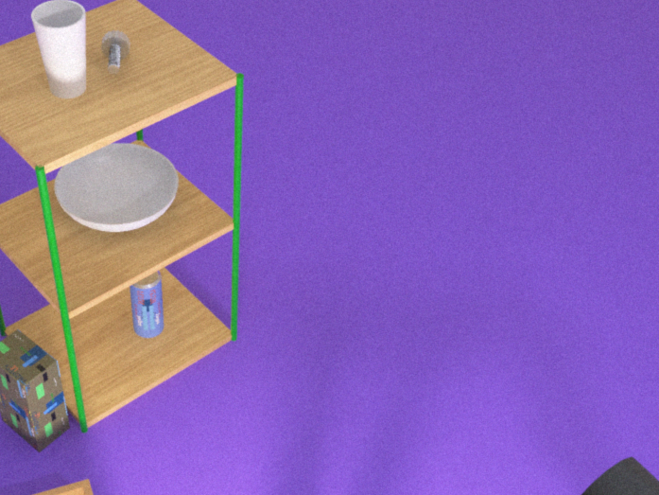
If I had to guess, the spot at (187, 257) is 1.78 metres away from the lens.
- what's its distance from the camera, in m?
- approx. 1.83 metres
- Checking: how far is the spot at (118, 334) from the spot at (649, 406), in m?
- approx. 0.9 metres
